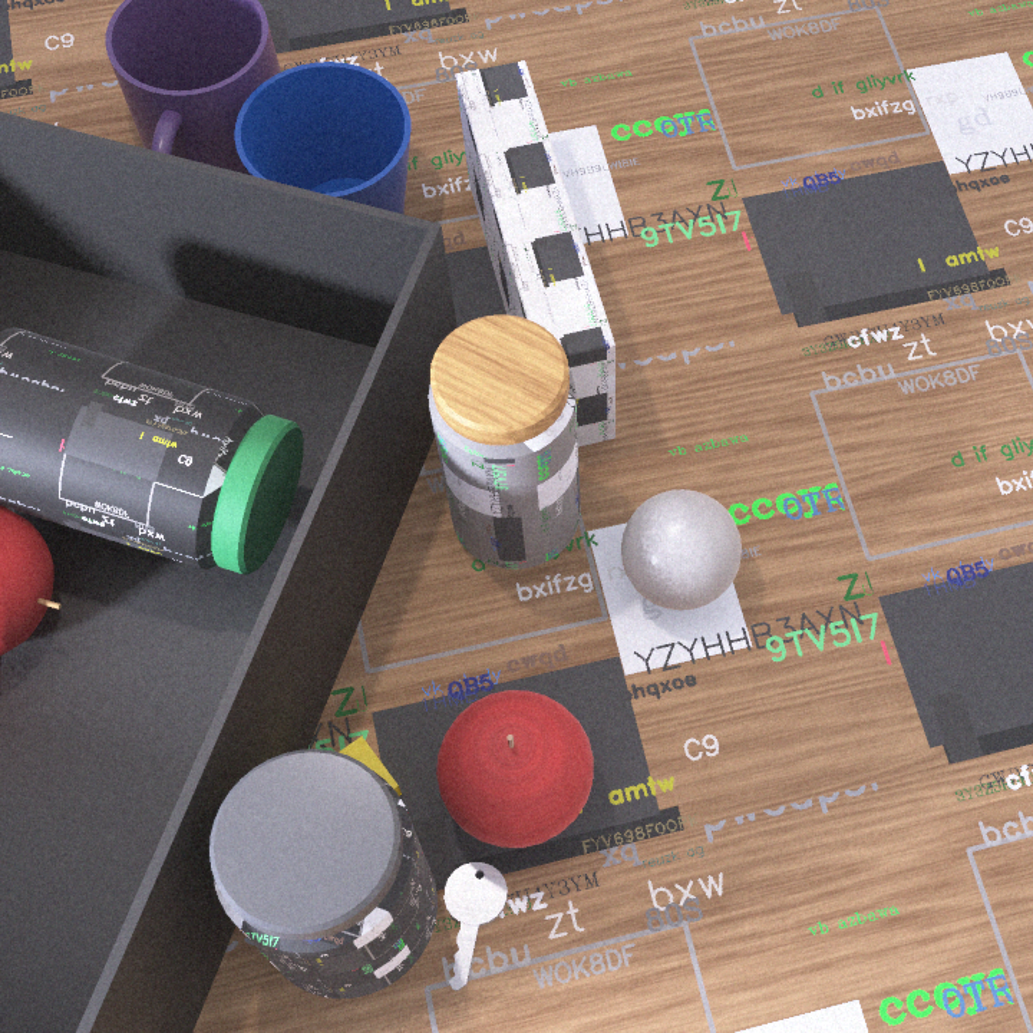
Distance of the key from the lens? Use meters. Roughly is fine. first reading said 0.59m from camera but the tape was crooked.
0.7m.
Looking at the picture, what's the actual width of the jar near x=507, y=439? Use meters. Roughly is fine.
0.06m.
